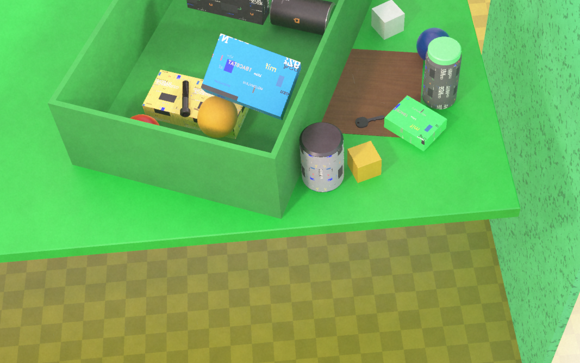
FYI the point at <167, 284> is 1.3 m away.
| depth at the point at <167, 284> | 1.3 m. |
